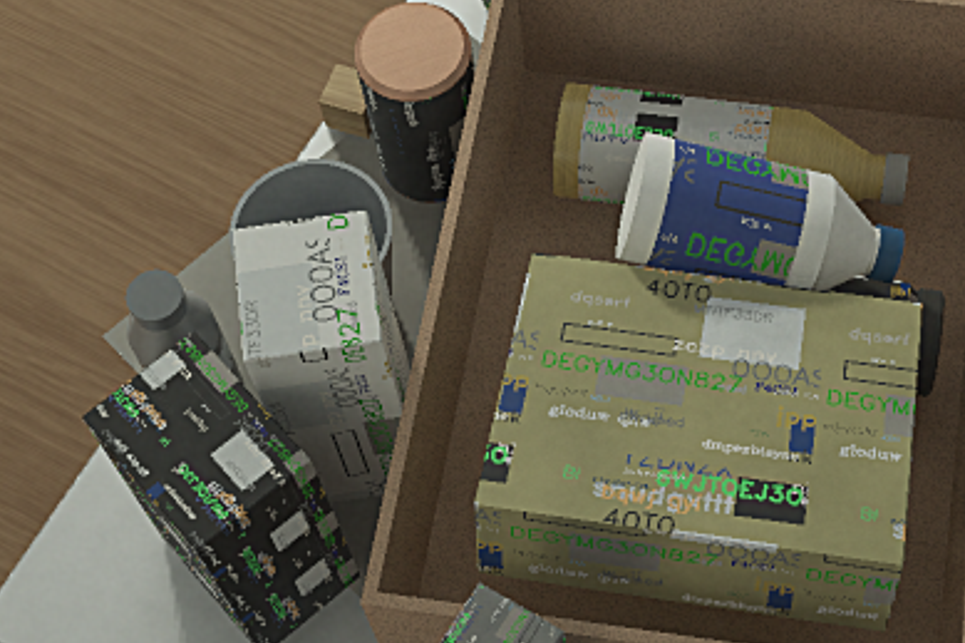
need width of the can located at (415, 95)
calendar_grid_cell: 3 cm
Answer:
5.7 cm
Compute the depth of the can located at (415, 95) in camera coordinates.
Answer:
109.1 cm
